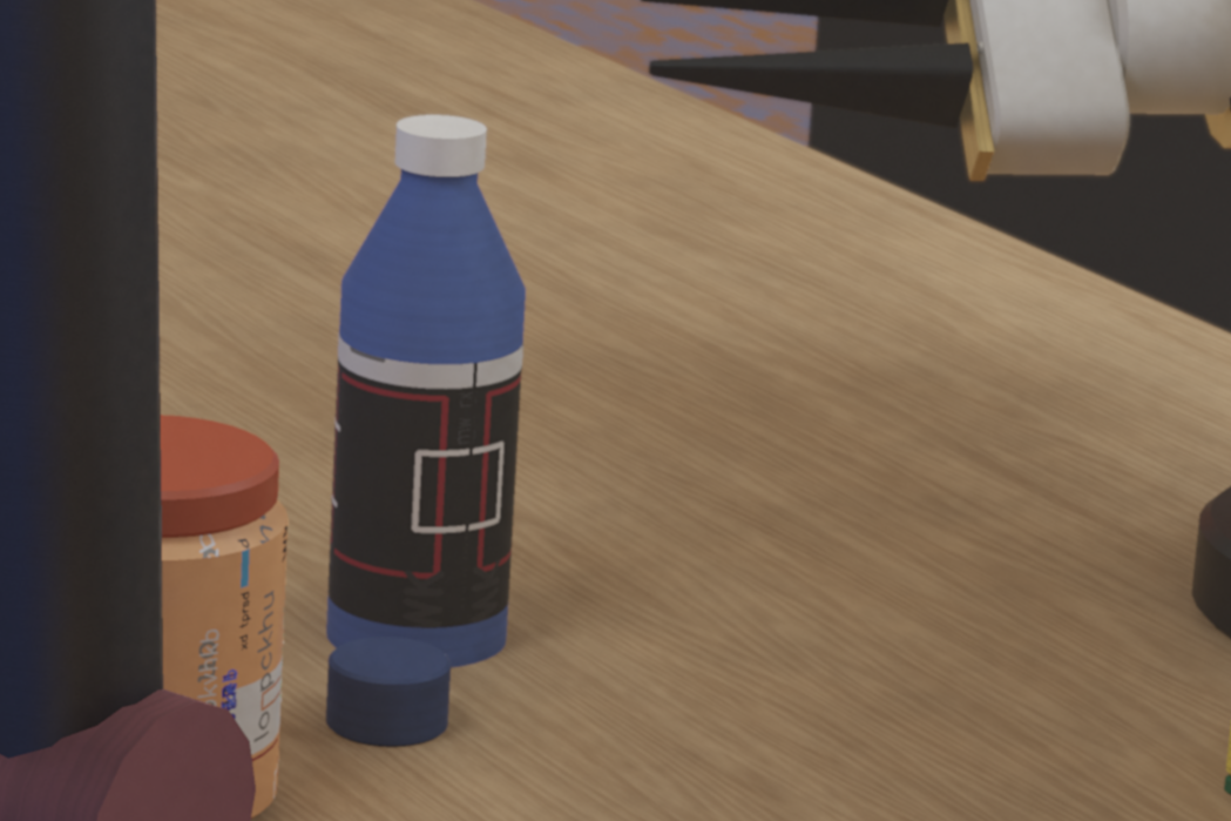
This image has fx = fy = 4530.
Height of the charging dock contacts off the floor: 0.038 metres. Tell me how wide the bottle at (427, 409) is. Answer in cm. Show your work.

Depth ≈ 152.6 cm
Endpoints: (337, 386), (519, 395)
Size in pixels = √((519 - 337)² + (395 - 386)²) = 182 px
True size = depth · size in pixels / focal length = 152.6 · 182 / 4530 = 6.1 cm
